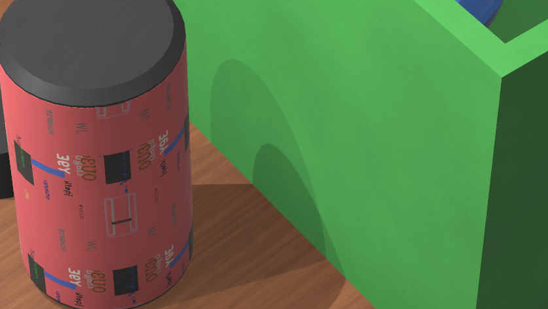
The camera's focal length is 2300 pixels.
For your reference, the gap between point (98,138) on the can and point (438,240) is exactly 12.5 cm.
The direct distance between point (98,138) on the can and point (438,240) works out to 12.5 cm.
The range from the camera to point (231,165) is 92.8 cm.
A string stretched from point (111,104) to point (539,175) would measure 14.8 cm.
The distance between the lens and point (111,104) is 78.7 cm.
